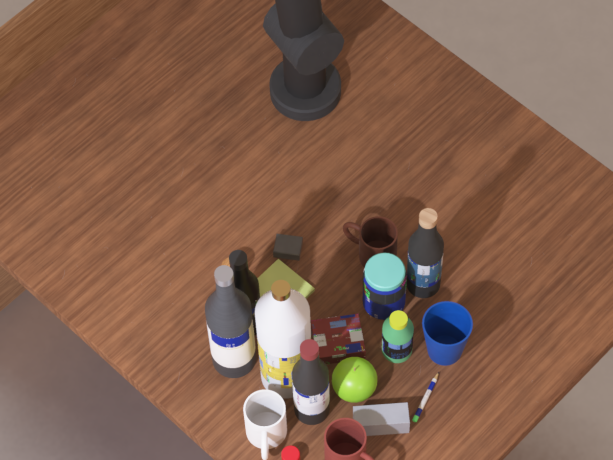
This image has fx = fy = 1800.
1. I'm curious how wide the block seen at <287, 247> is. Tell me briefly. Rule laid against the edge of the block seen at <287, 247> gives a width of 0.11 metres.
It's 0.11 metres.
